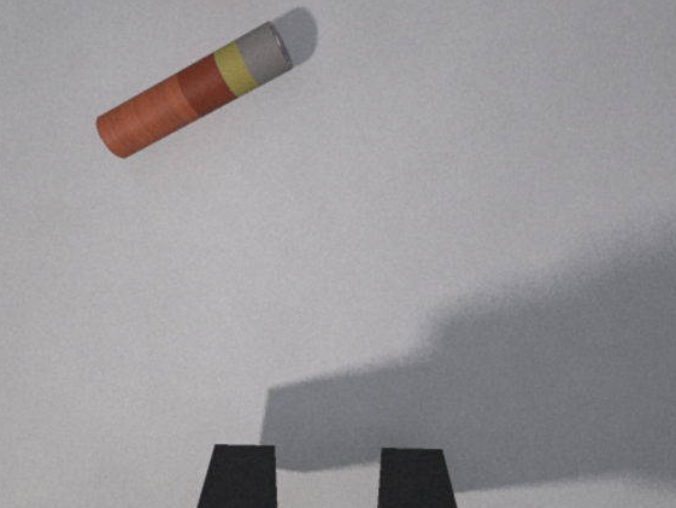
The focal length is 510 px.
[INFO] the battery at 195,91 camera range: 4.1 inches
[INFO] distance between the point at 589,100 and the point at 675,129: 0.7 inches
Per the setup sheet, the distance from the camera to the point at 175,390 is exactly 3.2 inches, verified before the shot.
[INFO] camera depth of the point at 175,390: 3.2 inches
